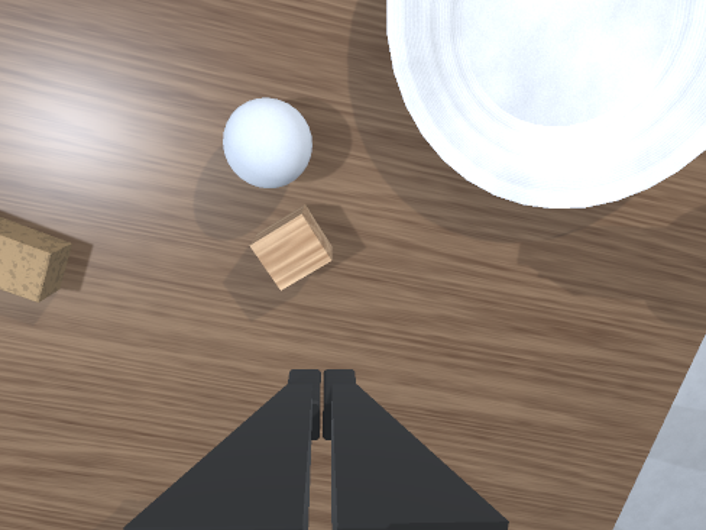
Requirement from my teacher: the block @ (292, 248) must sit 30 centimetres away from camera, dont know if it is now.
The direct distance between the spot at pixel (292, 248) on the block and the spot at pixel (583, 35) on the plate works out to 18.1 centimetres.
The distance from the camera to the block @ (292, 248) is 22.8 centimetres.
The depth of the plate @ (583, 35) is 22.4 centimetres.
